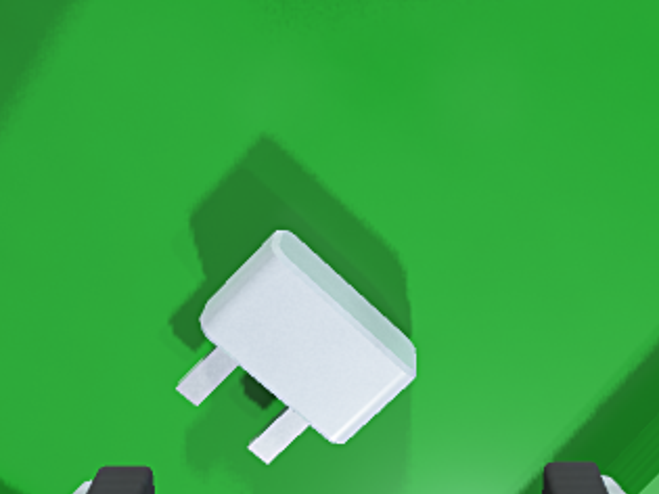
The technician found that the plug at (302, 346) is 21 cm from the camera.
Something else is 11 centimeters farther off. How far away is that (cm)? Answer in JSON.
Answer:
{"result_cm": 32}
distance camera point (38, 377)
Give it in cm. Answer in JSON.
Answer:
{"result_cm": 23.7}
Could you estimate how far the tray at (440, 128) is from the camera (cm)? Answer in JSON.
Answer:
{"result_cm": 21.4}
